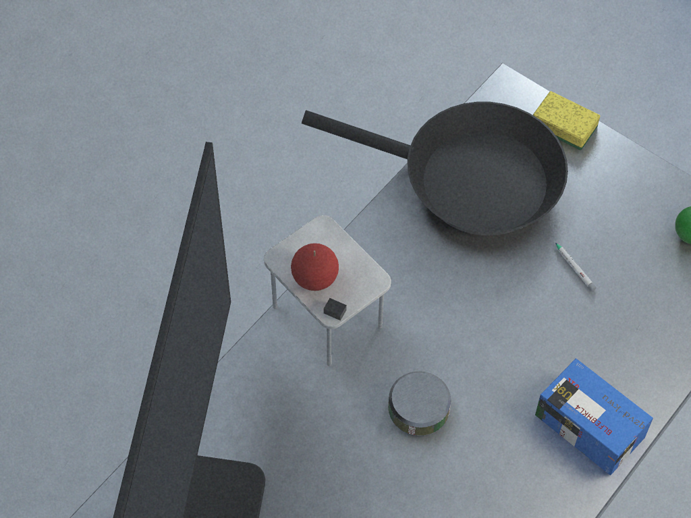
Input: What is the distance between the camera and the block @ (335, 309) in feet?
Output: 6.5 ft
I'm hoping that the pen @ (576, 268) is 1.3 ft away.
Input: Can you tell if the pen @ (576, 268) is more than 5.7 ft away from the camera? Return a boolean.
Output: true
